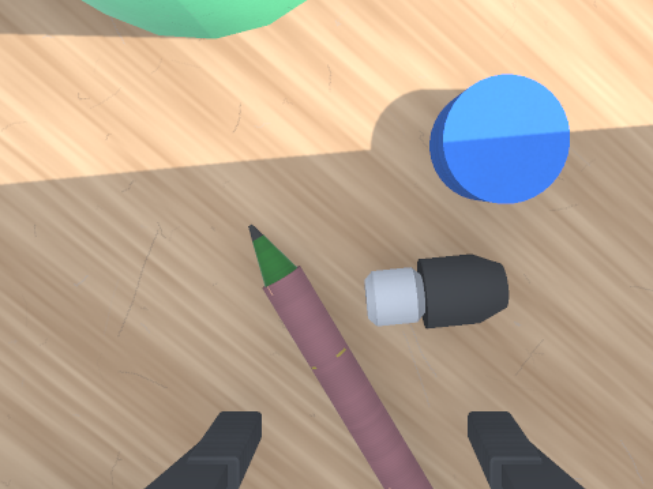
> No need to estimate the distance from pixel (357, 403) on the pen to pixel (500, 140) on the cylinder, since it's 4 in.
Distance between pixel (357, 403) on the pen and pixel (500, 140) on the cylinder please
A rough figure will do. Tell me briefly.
That's given as 4 in.
